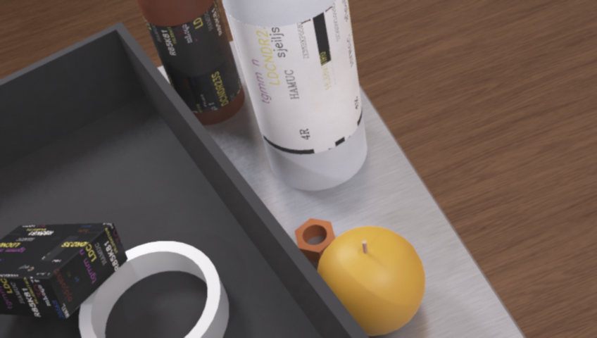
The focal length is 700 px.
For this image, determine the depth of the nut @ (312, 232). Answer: 19 in
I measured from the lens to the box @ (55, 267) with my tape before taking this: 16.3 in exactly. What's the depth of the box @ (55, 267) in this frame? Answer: 16.3 in
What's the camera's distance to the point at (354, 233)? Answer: 16.3 in
